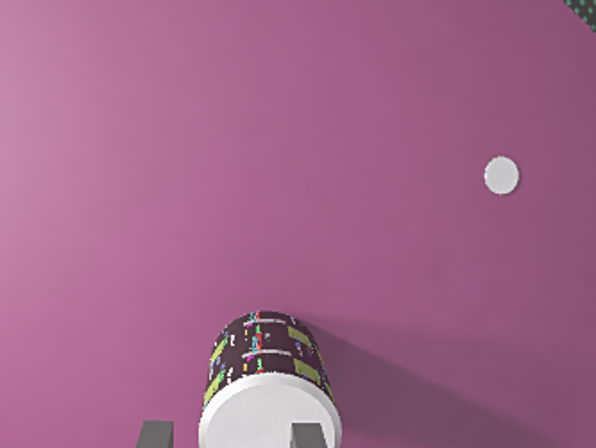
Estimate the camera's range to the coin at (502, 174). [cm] It's 38.2 cm away.
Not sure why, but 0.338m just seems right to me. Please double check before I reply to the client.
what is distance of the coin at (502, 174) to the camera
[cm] Roughly 38.2 cm from the viewpoint.
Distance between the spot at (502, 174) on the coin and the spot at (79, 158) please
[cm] Just about 27.8 cm.
